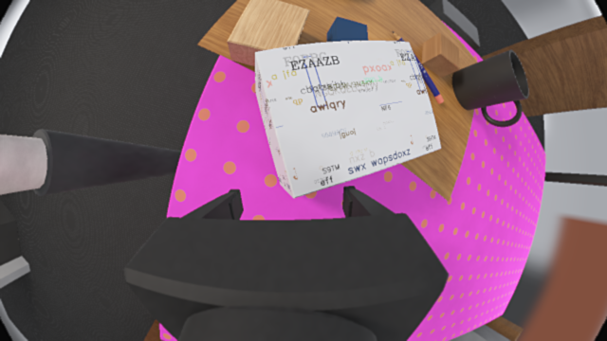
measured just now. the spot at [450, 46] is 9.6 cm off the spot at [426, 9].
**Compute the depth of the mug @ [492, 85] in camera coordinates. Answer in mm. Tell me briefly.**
Depth: 151 millimeters.

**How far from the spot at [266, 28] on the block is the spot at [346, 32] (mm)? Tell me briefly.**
It comes to 66 millimeters.

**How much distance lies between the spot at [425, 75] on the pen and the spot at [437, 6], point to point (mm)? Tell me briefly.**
Straight line: 1105 millimeters.

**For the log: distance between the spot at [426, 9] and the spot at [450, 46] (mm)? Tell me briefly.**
That's given as 96 millimeters.

